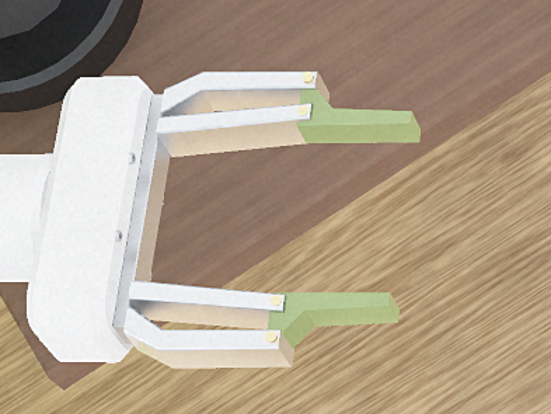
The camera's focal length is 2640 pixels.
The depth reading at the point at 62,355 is 103.9 cm.
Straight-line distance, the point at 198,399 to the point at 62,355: 92.7 cm.
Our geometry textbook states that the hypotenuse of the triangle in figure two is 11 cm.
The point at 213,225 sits 124.7 cm from the camera.
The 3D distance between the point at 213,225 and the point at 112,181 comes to 21.5 cm.
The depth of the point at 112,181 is 103.5 cm.
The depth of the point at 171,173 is 125.9 cm.
